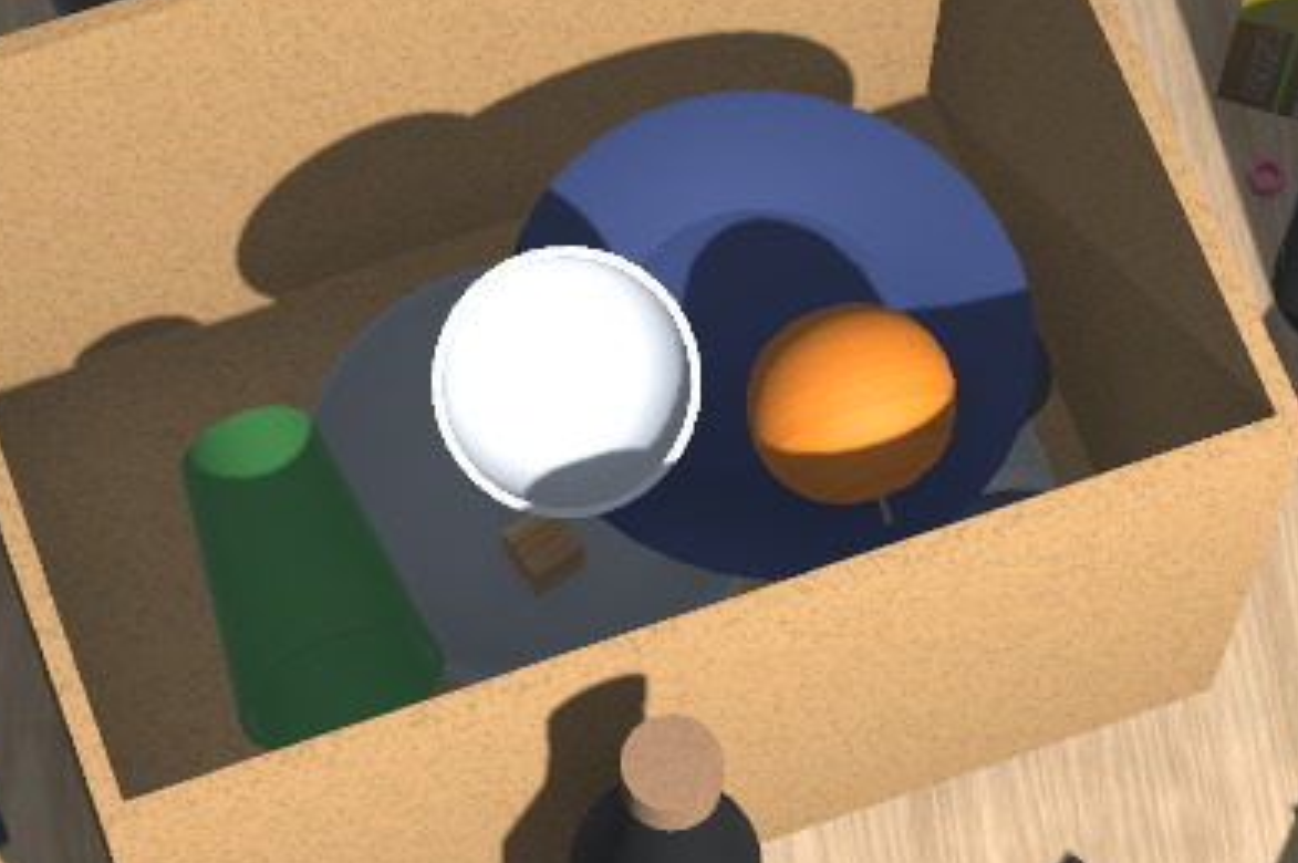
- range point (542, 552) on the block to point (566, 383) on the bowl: 12 cm
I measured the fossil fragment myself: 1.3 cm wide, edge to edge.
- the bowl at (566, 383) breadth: 8 cm
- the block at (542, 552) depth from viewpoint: 150 cm
